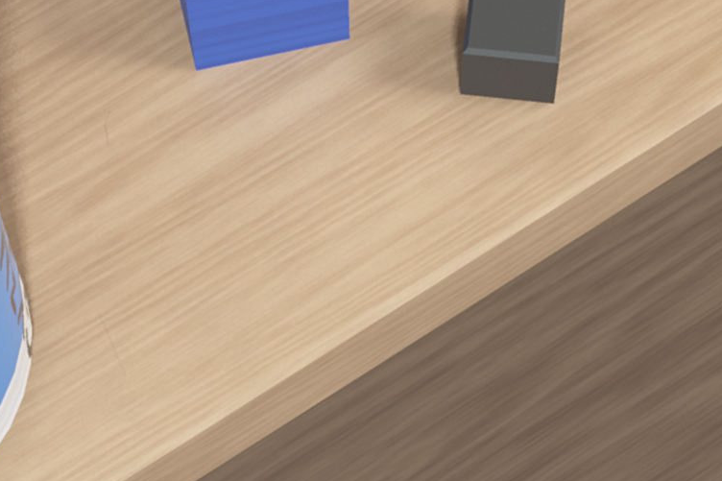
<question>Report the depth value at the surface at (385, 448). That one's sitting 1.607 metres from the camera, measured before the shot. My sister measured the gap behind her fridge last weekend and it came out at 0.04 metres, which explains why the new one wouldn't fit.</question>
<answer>1.607 metres.</answer>
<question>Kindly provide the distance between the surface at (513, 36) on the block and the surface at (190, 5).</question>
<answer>0.075 metres.</answer>
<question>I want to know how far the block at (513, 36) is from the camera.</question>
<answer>0.599 metres.</answer>
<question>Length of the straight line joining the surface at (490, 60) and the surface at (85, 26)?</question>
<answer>0.102 metres.</answer>
